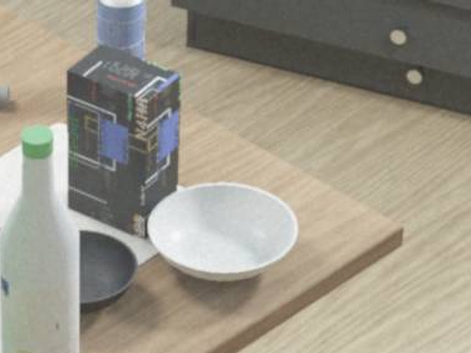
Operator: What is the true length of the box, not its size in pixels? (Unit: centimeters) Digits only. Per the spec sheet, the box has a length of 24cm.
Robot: 24
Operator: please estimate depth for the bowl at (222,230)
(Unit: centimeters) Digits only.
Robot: 341
